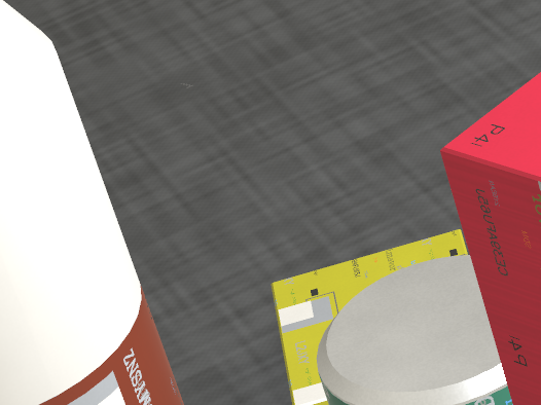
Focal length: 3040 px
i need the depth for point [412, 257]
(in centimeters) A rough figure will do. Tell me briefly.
Somewhere near 107 cm.
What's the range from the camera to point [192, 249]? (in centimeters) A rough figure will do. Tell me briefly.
Roughly 117 cm.
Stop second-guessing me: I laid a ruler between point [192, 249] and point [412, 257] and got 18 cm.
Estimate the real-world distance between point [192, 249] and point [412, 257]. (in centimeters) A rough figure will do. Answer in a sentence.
The answer is 18 cm.
